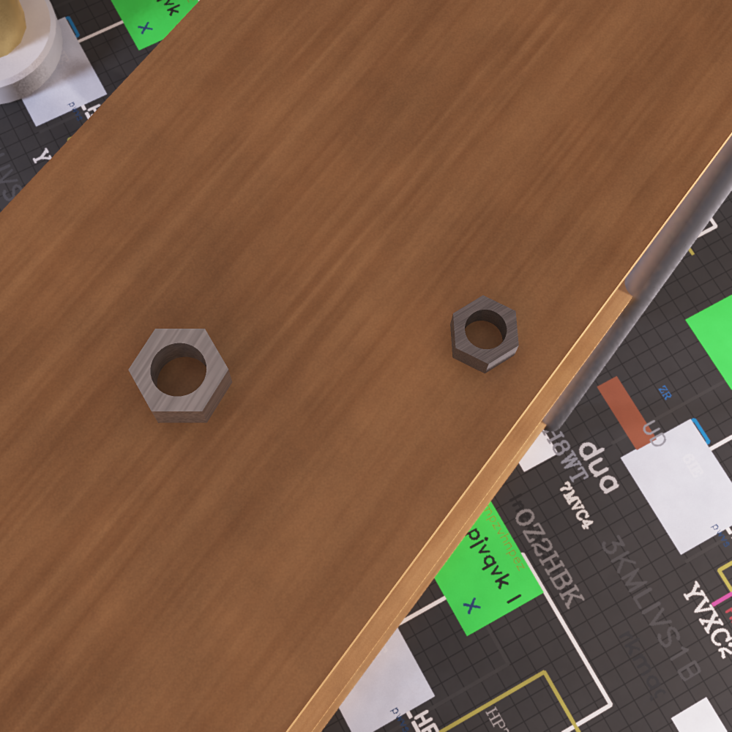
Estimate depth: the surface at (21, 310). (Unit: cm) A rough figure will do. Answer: around 37 centimeters
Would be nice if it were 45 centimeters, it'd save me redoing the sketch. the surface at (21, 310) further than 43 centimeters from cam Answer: no
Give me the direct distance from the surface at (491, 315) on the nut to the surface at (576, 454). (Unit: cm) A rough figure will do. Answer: around 66 centimeters
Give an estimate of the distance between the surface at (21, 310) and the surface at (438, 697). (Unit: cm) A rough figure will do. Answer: around 66 centimeters
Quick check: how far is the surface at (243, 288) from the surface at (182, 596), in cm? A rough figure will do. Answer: around 10 centimeters
